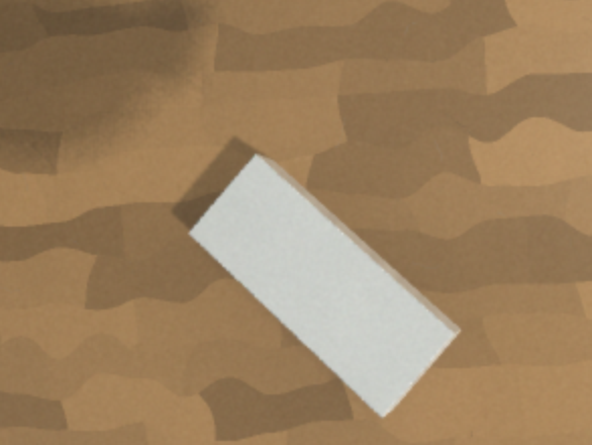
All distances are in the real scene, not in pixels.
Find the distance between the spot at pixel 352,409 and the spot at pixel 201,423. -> 2.2 inches.
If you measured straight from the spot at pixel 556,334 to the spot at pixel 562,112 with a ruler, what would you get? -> 3 inches.
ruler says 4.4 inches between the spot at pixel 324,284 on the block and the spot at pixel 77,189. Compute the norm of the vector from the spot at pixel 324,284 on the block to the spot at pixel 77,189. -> 4.4 inches.
